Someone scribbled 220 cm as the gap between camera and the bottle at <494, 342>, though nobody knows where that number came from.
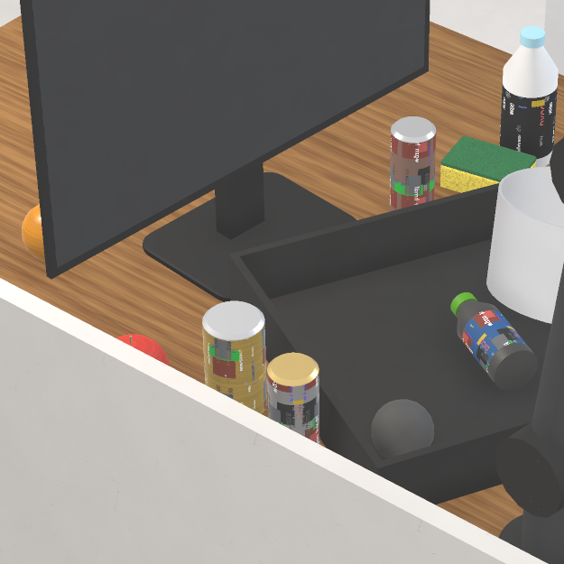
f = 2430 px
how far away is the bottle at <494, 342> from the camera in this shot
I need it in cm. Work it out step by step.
Actual size ~ 5.3 cm
Edge pixels: (473, 354), (510, 324)
Apparent size = sqrt((510 - 473)**2 + (354 - 324)**2) = 48 px
Distance = focal length * actual size / apparent size = 2430 * 5.3 / 48 = 268.3 cm
